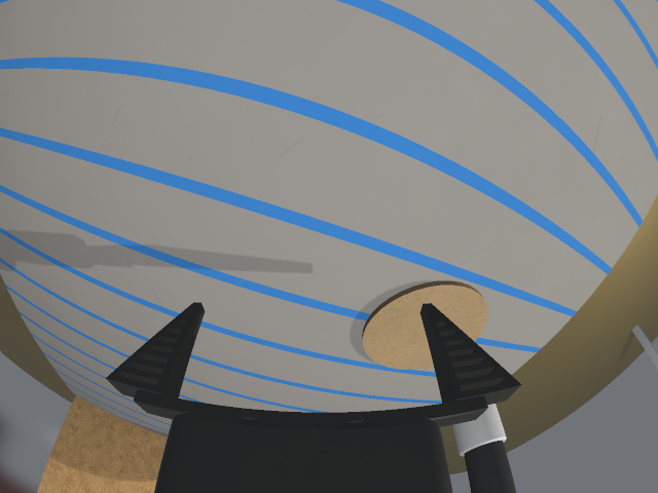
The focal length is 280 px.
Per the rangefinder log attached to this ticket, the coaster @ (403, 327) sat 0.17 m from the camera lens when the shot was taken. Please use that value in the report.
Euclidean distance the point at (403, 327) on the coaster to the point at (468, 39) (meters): 0.162
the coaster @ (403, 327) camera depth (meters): 0.17
